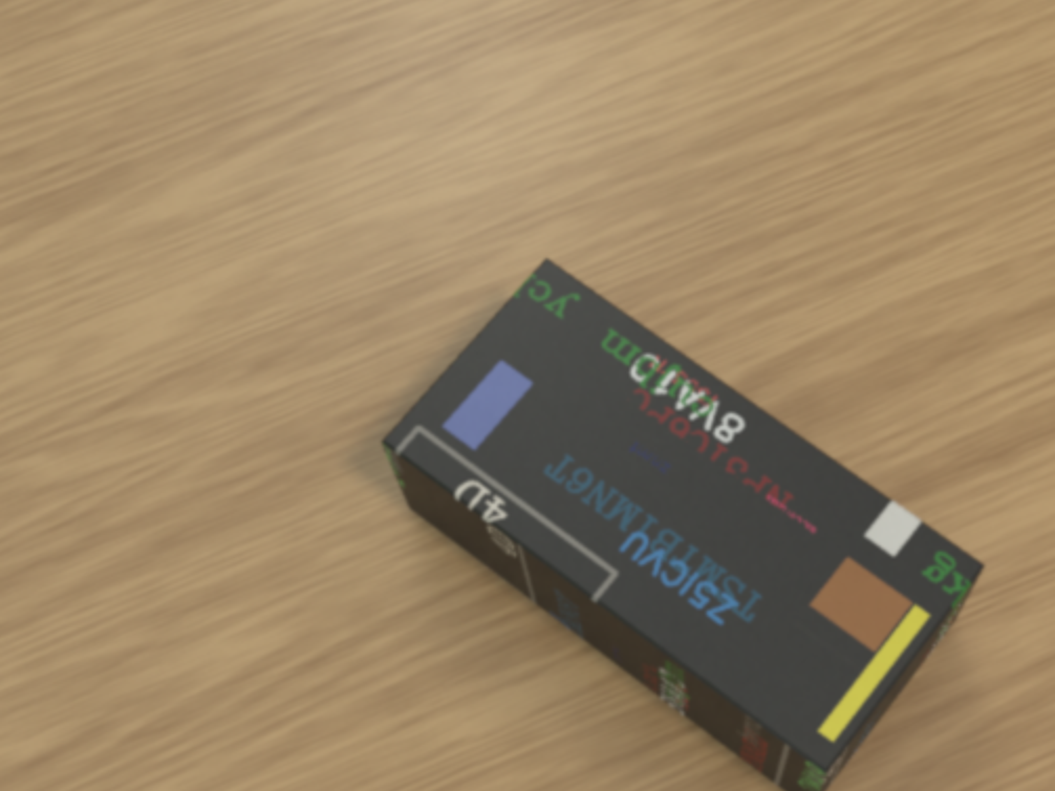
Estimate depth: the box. Approximately 0.396 m
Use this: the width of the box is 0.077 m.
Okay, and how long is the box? Approximately 0.141 m
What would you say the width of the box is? 0.077 m
